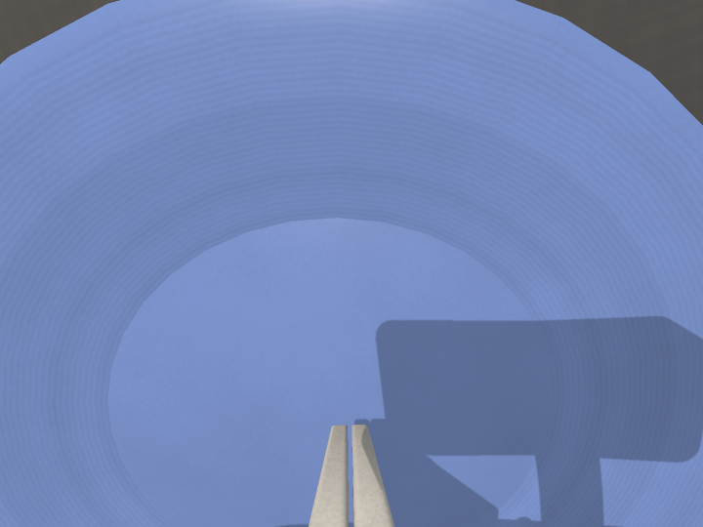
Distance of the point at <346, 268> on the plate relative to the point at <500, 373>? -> ~5 centimetres.
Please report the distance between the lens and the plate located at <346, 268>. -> ~10.4 centimetres.
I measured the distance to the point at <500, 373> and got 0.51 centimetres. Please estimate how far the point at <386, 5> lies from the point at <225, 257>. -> ~6.1 centimetres.
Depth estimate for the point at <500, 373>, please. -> It looks closer to 11.7 centimetres, so I'd double-check that 0.51 centimetres.
